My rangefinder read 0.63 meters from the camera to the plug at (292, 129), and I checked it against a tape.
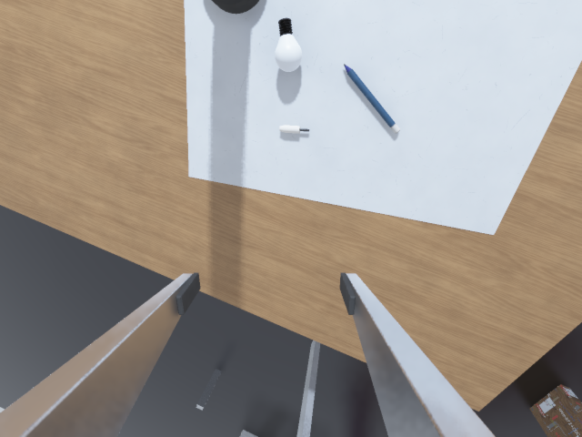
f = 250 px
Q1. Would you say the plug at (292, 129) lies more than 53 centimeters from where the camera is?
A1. Yes.

